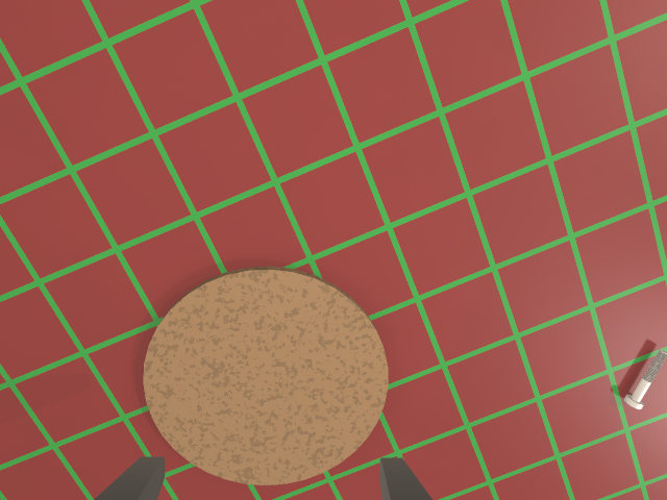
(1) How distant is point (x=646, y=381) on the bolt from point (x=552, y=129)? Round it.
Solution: ~0.12 m.
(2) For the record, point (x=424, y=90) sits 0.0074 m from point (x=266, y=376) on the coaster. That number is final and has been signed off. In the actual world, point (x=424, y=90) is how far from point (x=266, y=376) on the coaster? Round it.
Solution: About 0.13 m, going by the photo. Is 0.0074 m a typo?
